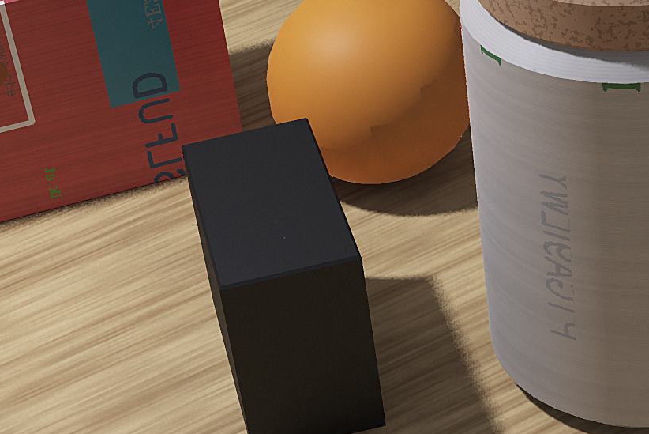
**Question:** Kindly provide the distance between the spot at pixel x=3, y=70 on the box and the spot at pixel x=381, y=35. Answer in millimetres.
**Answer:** 122

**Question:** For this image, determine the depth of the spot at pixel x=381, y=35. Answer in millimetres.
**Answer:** 556

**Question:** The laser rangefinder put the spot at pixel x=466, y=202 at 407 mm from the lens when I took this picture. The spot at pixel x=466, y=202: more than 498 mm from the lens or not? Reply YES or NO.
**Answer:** NO

